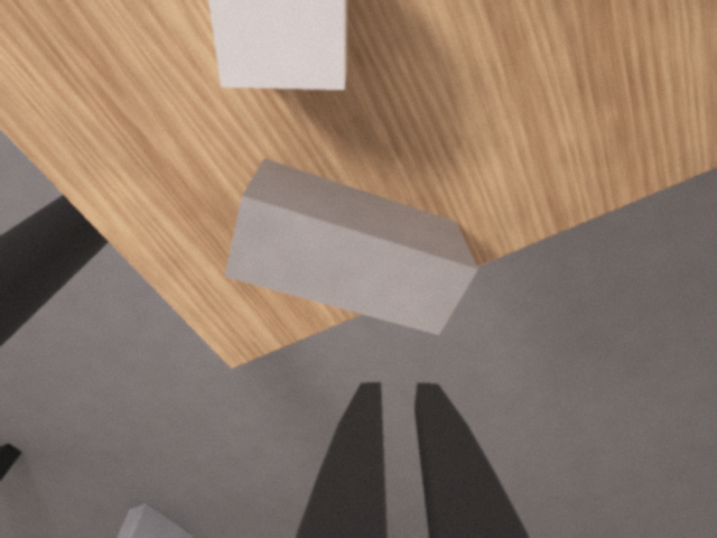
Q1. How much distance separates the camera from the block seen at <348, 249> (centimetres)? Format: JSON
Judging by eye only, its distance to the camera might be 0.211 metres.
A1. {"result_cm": 16.3}

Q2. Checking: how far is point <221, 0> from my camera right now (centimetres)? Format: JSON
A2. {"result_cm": 12.3}

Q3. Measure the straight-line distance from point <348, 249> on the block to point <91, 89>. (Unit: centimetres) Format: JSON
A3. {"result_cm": 12.6}

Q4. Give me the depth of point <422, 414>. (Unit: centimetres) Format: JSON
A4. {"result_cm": 10.8}

